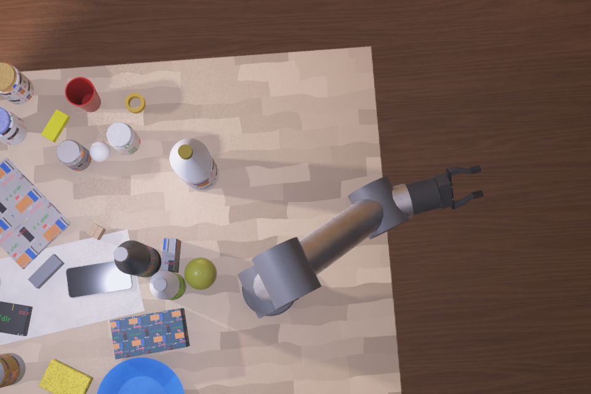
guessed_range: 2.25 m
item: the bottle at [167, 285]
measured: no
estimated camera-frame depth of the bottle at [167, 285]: 1.9 m
